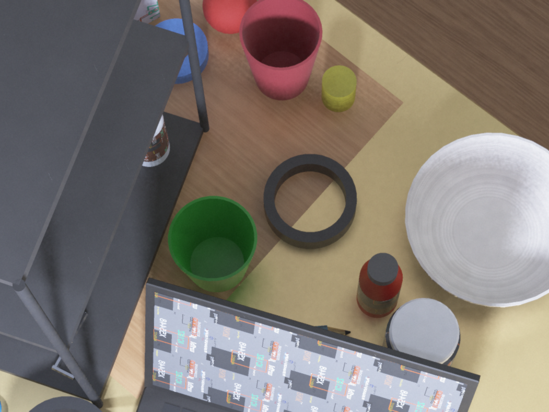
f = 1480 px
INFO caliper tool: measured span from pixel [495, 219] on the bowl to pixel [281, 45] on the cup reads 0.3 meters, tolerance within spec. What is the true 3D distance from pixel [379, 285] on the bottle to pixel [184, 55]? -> It comes to 0.29 meters.
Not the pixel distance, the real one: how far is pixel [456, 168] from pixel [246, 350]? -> Straight line: 0.33 meters.
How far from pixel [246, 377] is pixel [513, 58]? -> I get 1.35 meters.
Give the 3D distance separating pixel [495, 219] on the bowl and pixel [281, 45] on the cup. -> Using the given value, 0.3 meters.
